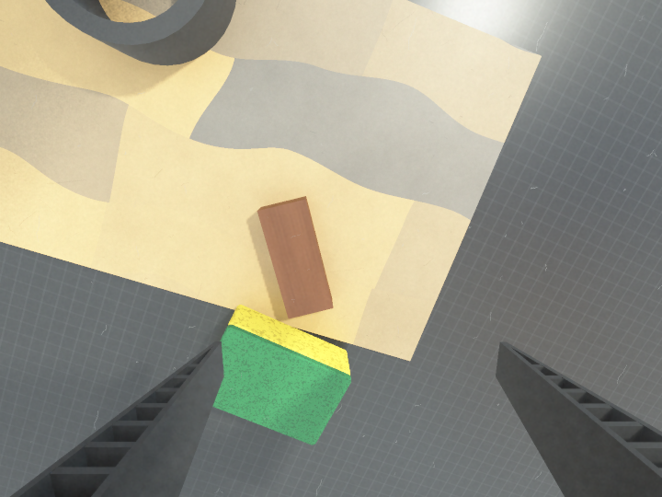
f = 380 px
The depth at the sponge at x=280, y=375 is 25.3 centimeters.
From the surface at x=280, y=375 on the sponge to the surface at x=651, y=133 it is 30.8 centimeters.
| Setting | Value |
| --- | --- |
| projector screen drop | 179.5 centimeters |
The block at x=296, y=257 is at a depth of 25.6 centimeters.
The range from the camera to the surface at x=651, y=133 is 26.7 centimeters.
